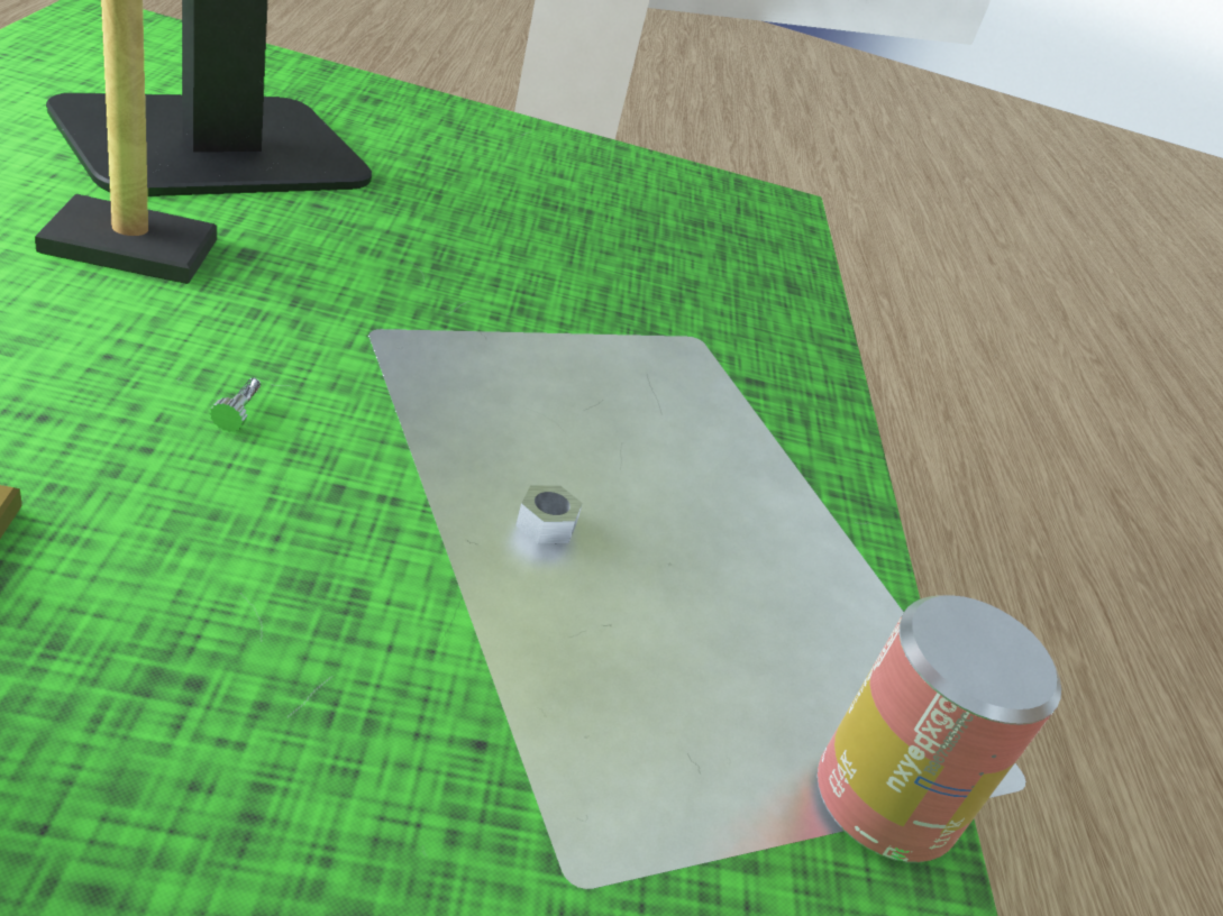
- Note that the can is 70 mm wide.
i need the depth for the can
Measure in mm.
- 445 millimetres
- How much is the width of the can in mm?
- 70 millimetres
